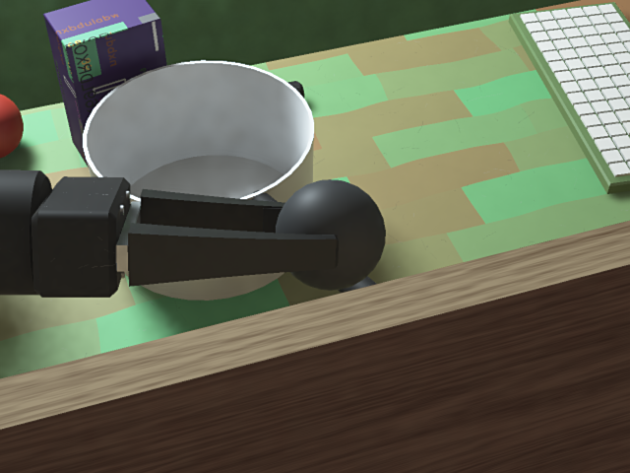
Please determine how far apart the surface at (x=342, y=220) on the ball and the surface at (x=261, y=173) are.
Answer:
Estimated: 0.522 m.
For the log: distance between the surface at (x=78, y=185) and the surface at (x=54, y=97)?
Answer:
That's roughly 1.008 m.
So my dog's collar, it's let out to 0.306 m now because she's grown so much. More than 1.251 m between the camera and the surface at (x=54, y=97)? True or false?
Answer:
true
